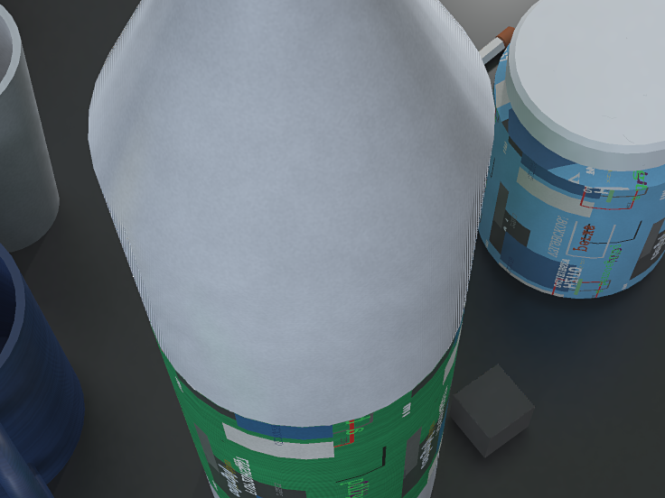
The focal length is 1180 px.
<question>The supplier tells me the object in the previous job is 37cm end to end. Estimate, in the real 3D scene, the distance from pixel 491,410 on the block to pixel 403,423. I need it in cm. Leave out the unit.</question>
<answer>12.7</answer>
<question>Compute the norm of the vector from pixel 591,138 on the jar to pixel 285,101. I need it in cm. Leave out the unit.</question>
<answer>20.8</answer>
